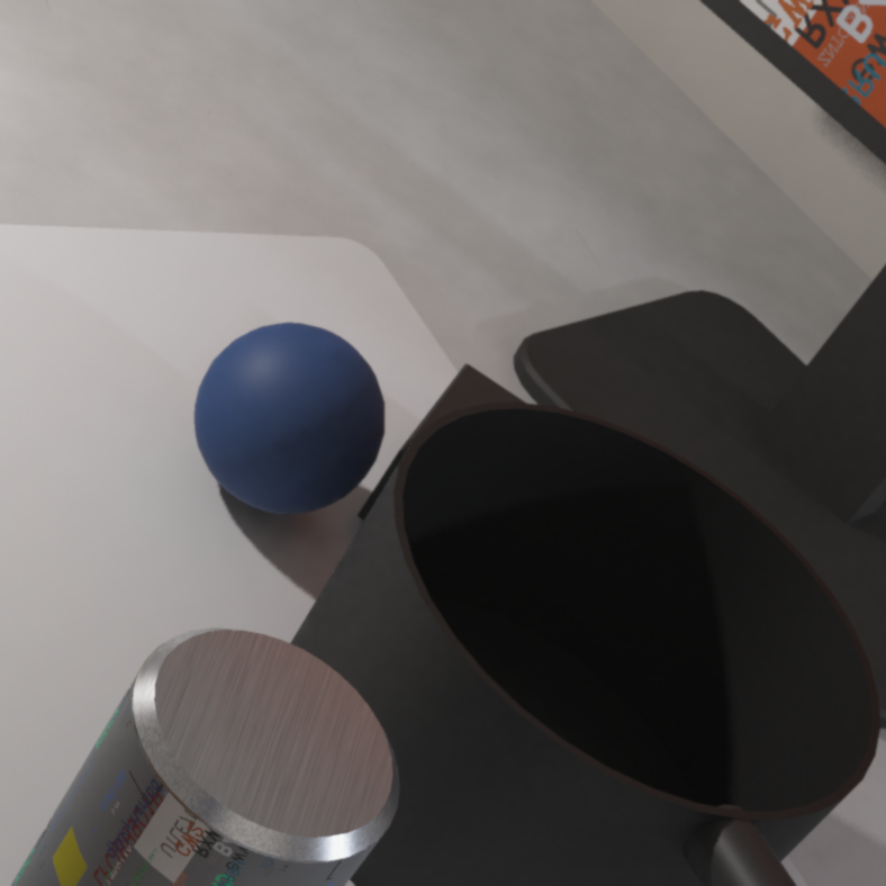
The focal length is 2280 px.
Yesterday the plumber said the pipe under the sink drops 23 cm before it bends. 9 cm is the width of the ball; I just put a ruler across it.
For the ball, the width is 9 cm.
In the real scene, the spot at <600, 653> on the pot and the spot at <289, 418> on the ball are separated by 20 cm, point to point.
